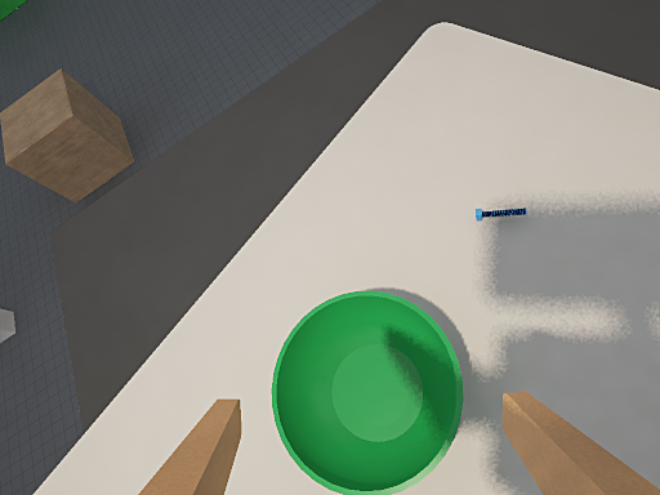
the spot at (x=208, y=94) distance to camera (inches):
59.9
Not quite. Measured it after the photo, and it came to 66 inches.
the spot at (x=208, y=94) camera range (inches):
66
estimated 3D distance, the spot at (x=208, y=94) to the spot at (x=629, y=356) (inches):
66.6
